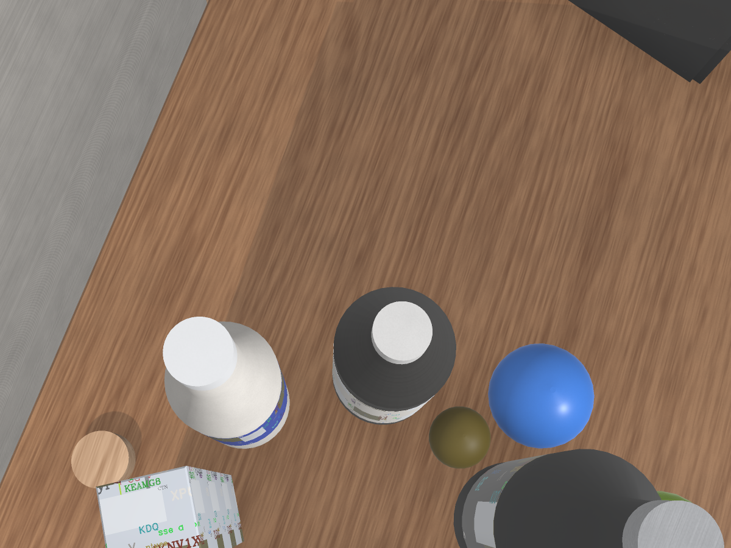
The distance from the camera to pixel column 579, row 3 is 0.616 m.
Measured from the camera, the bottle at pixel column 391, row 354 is 0.408 m away.
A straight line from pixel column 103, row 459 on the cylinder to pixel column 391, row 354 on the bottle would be 0.206 m long.
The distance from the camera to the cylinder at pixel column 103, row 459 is 0.521 m.
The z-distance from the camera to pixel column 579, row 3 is 0.616 m.
